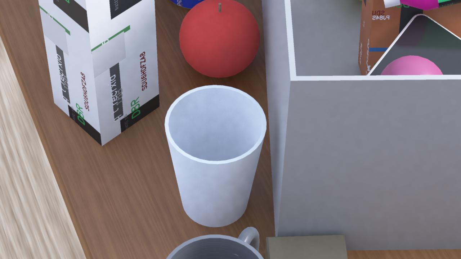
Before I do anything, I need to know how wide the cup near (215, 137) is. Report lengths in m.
0.08

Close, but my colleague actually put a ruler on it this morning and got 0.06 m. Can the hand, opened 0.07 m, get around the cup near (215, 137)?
Yes

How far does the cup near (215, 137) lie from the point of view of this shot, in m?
0.8

